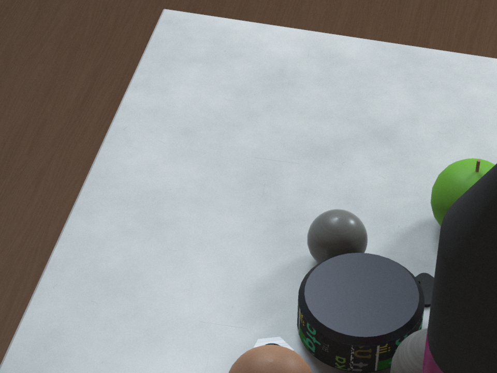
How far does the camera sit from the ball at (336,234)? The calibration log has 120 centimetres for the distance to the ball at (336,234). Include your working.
Depth ≈ 120.0 cm (from the question)
No estimate is needed, so the answer is 120.0 cm.
